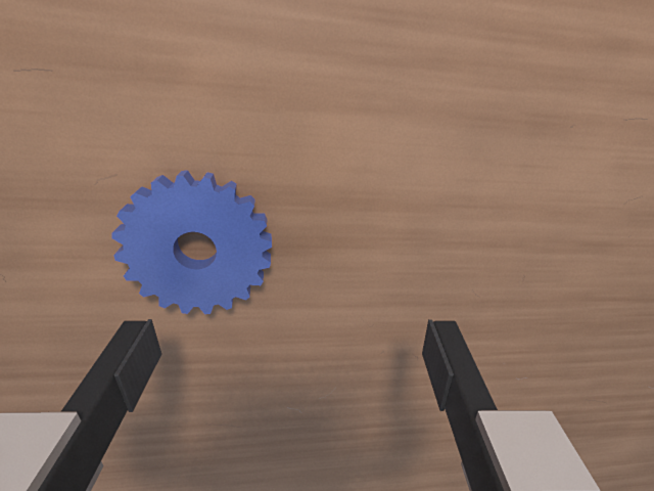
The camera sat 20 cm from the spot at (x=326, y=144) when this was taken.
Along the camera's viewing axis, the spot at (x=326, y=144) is 20 cm out.
